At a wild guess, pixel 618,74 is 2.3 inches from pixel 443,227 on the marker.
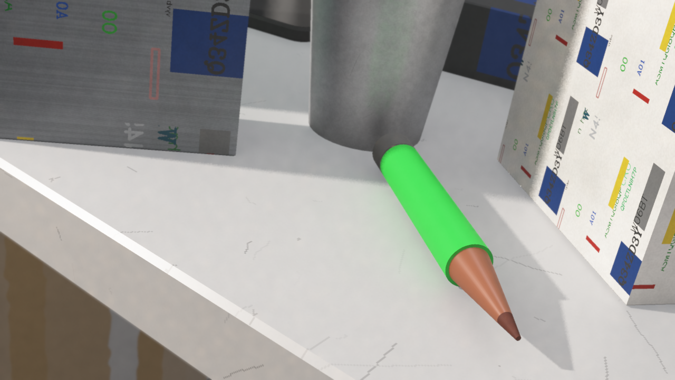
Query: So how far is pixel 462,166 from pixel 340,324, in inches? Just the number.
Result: 4.9
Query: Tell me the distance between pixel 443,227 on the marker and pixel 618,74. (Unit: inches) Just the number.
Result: 2.9
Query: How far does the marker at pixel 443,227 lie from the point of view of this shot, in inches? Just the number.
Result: 10.1
